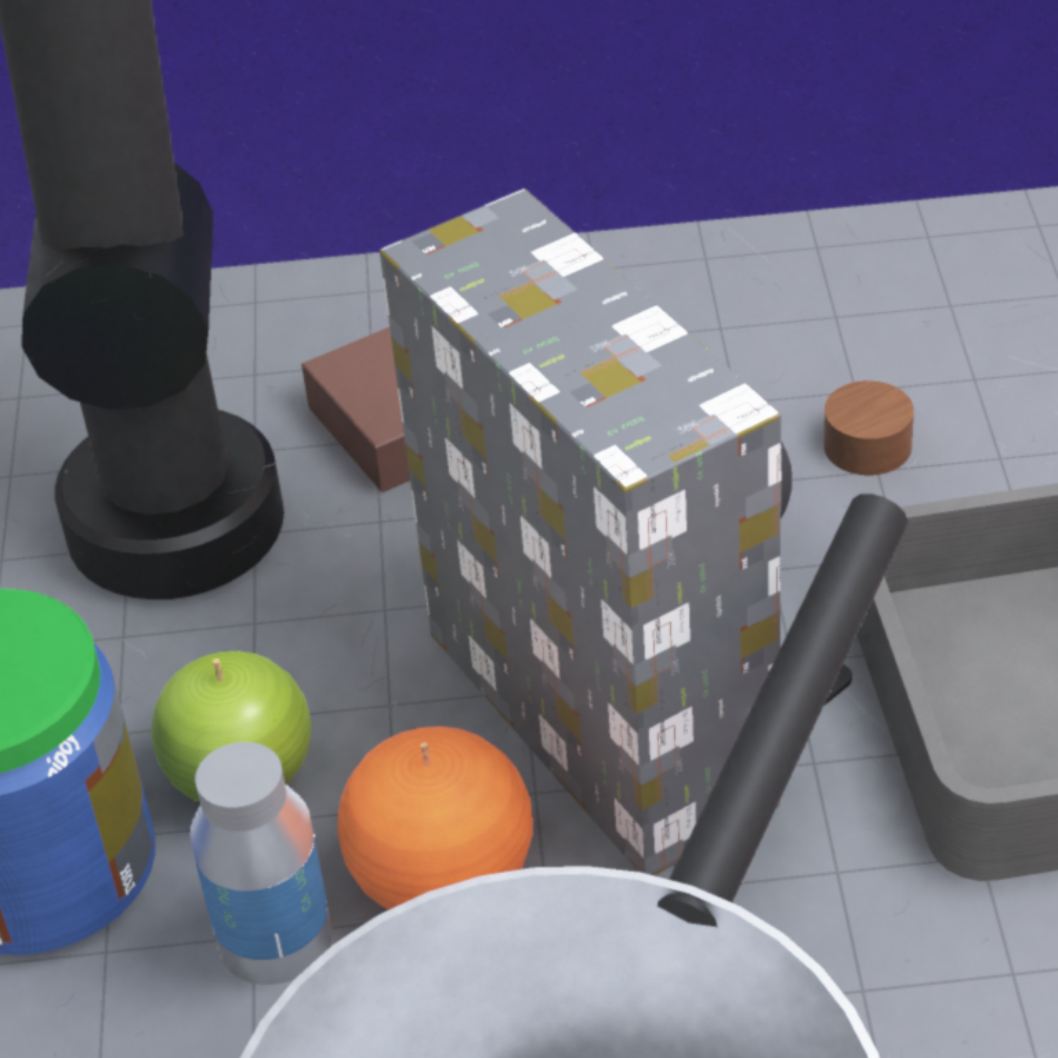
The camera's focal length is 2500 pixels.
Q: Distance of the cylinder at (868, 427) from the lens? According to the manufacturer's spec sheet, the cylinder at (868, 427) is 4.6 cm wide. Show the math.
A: True size = 4.6 cm (your figure)
Opposite edges: (825, 426), (912, 429)
Apparent size = √((912 - 825)² + (429 - 426)²) = 87 px
Distance = focal length × true size / apparent size = 2500 × 4.6 / 87 = 132.2 cm
